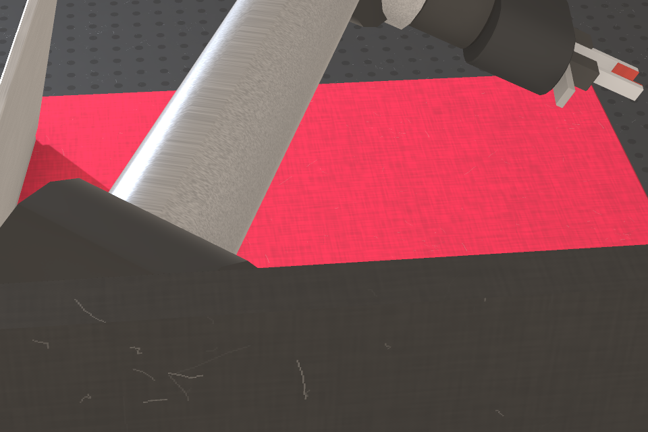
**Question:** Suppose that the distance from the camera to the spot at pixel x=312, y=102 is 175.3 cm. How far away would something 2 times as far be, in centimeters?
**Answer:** That comes to 350.6 cm.

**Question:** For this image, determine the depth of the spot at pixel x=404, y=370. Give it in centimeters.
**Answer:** The camera is 59.2 cm from the spot at pixel x=404, y=370.

